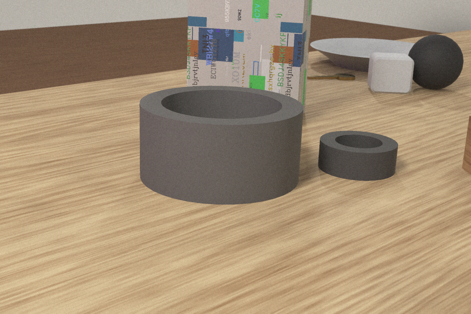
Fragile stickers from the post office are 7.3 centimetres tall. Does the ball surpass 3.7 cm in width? yes
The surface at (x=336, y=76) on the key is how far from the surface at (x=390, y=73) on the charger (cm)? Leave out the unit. 8.1
